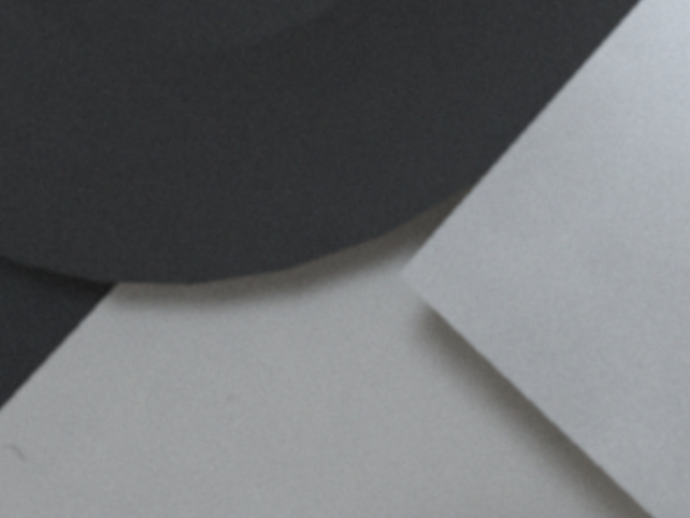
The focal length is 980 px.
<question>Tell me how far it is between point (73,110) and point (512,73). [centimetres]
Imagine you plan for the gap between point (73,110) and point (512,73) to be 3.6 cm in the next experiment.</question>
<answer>8.7</answer>
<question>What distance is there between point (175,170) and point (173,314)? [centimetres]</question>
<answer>3</answer>
